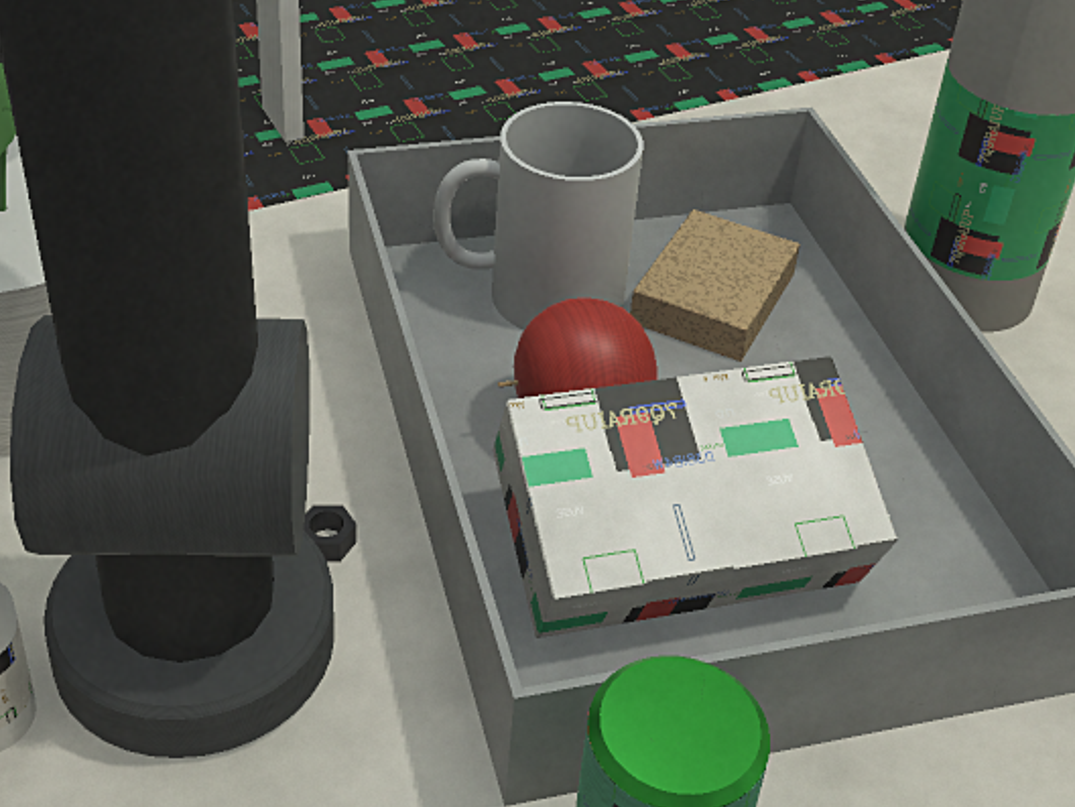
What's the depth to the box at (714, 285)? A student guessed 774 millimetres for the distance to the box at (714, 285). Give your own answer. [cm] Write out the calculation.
True span ≈ 7.6 cm
Edge pixels: (654, 261), (775, 304)
Span in the image = √((775 − 654)² + (304 − 261)²) = 128 px
Focal length ≈ 1530 px
Depth = focal length × true span ÷ span in the image = 1530 × 7.6 ÷ 128 = 90.8 cm
